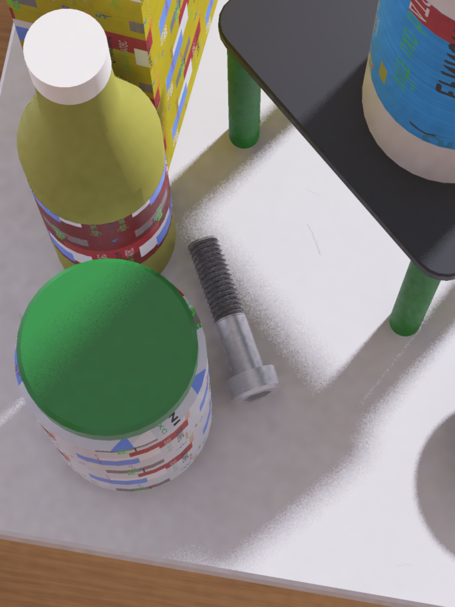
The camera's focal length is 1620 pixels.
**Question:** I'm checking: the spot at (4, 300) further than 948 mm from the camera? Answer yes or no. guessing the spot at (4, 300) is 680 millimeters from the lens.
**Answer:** no

